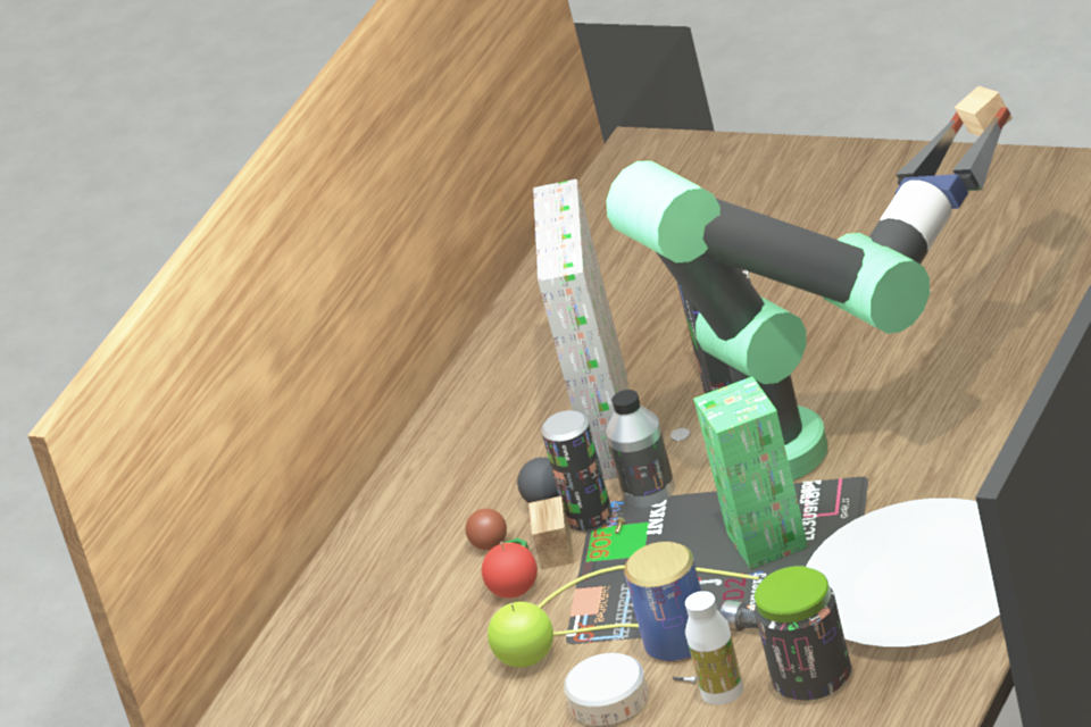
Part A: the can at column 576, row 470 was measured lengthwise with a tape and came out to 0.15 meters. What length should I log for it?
0.15 meters.
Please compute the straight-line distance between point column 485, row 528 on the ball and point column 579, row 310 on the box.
Approximately 0.29 meters.
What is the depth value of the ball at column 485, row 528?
Approximately 5.25 meters.
